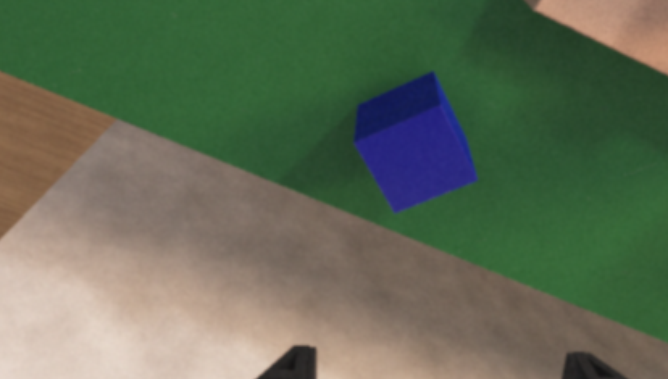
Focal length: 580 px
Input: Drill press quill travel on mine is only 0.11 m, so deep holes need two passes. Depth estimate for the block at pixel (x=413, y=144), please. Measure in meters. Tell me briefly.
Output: Around 0.242 m.
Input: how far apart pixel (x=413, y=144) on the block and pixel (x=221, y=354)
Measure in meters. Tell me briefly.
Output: About 0.422 m.
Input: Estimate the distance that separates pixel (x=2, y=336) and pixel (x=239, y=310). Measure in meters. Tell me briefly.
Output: Straight line: 0.218 m.
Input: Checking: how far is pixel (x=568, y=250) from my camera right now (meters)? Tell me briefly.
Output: Roughly 0.314 m.
